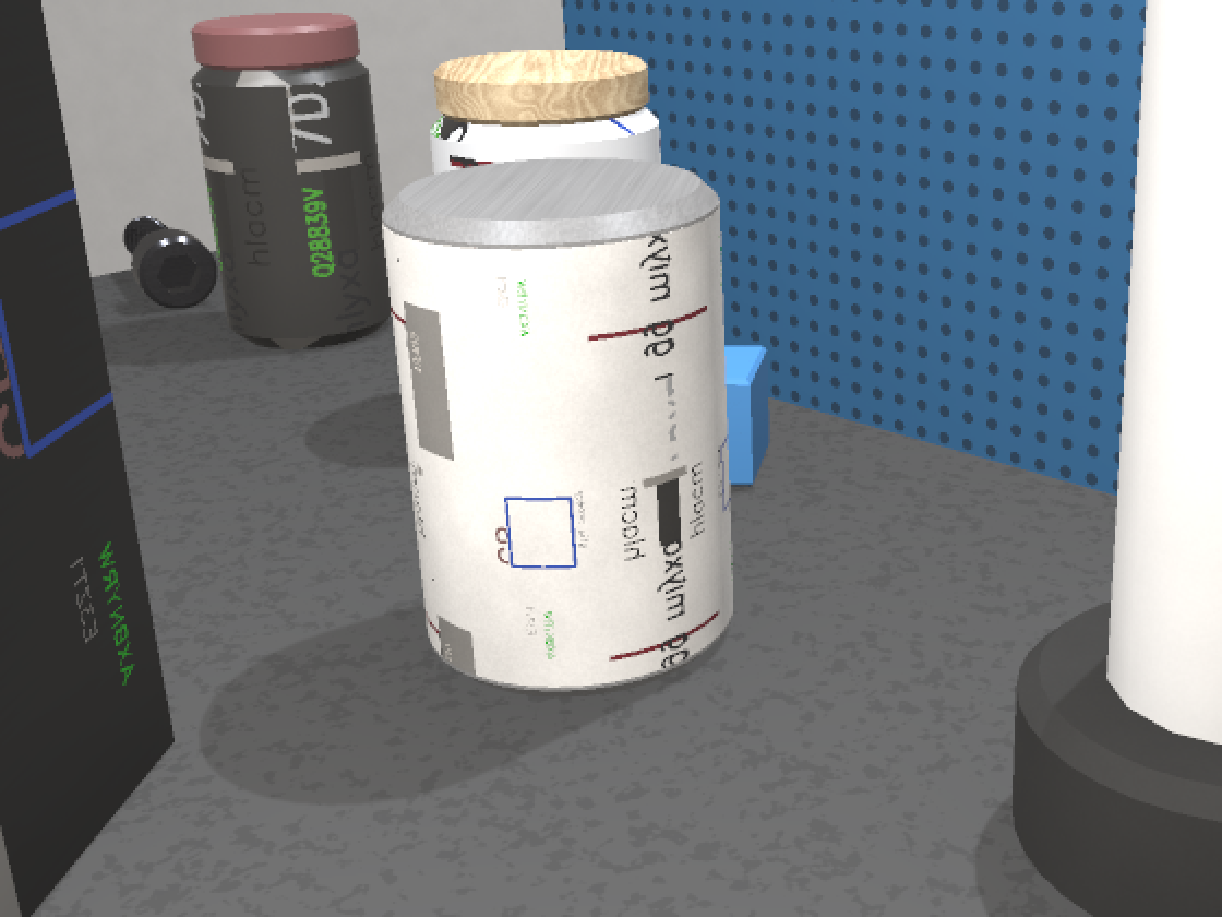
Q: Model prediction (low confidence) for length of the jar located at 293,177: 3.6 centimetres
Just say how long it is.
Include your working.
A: Distance ≈ 57.2 cm
Endpoints: (273, 14), (310, 346)
Apparent size = √((310 - 273)² + (346 - 14)²) = 334 px
Focal length ≈ 1530 px
True size = distance · apparent size / focal length = 57.2 · 334 / 1530 = 12.5 cm
